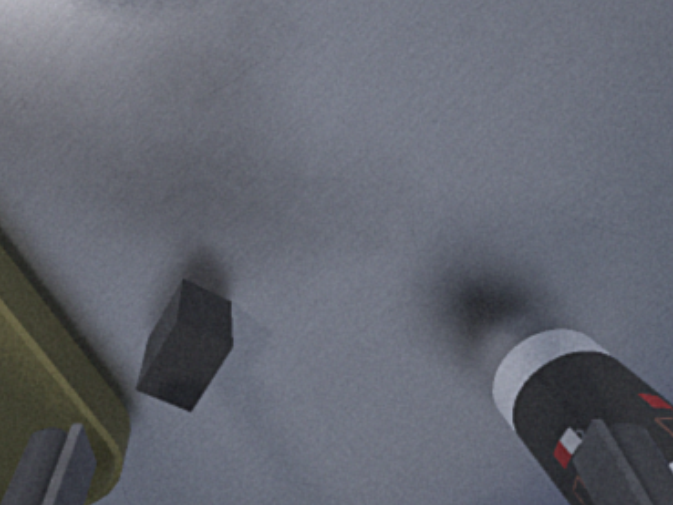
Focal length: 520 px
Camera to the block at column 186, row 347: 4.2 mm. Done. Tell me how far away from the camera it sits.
It looks closer to 155 mm, so I'd double-check that 4.2 mm.
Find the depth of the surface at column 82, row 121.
150 mm.
